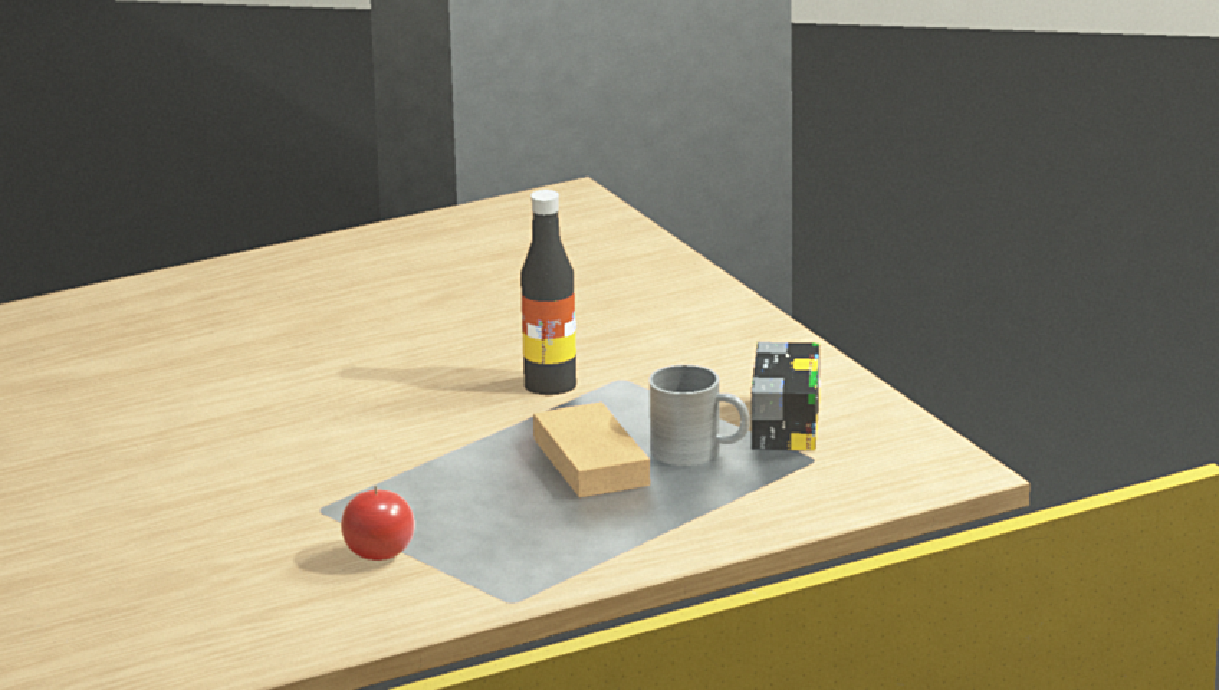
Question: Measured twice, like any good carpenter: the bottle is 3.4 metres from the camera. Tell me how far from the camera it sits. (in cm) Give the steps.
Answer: Distance = 340.0 cm, as given
Answer: 340.0 cm
